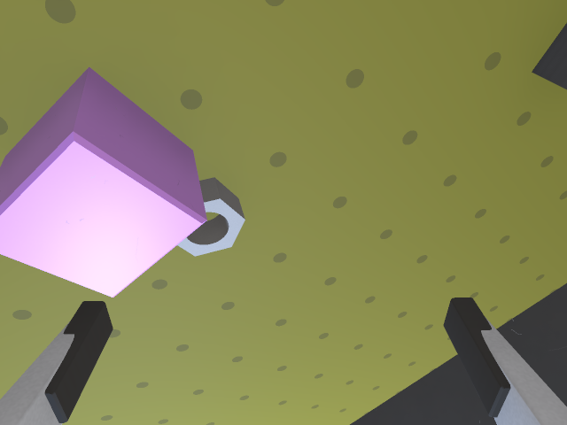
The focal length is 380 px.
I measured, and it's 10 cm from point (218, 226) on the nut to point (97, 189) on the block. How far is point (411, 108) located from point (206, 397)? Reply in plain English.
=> It comes to 33.4 cm.
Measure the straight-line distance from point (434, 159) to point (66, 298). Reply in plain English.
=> 25.9 cm
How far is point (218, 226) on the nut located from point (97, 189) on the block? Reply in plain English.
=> According to the information above, 10 cm.
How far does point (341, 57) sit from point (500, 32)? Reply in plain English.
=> Straight line: 9.3 cm.
